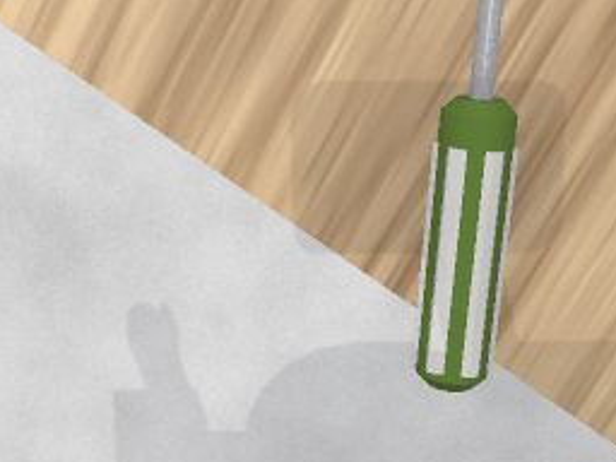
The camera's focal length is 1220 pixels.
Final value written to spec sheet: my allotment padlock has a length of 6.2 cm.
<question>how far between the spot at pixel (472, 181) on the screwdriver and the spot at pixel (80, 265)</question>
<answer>around 9.2 cm</answer>
